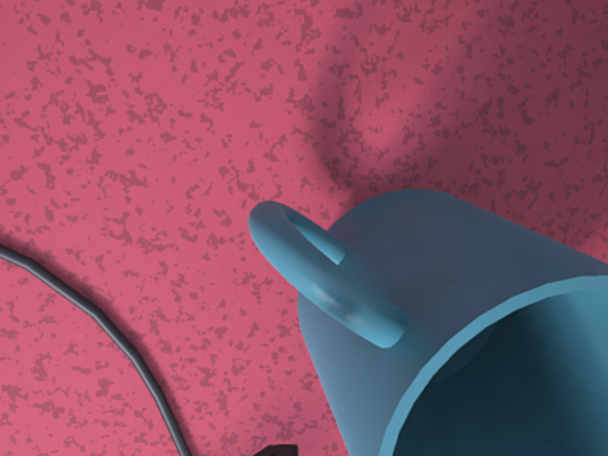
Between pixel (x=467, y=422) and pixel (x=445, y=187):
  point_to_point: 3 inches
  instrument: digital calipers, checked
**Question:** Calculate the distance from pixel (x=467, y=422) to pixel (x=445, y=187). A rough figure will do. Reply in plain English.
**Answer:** Measured in 3D, the distance from pixel (x=467, y=422) to pixel (x=445, y=187) is 3 inches.

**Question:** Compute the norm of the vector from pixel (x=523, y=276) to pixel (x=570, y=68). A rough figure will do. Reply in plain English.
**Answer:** Straight-line distance, pixel (x=523, y=276) to pixel (x=570, y=68): 4 inches.

